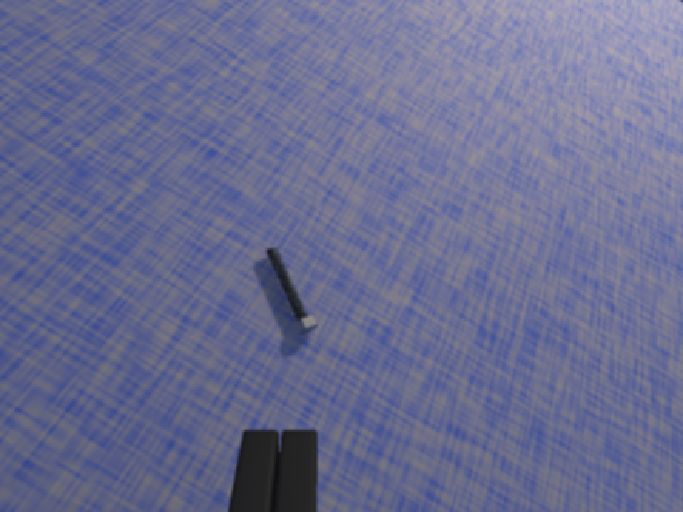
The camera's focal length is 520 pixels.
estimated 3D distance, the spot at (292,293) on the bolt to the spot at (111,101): 0.12 m.
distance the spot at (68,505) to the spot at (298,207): 0.13 m.
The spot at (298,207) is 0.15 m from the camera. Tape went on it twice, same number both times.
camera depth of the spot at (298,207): 0.15 m.
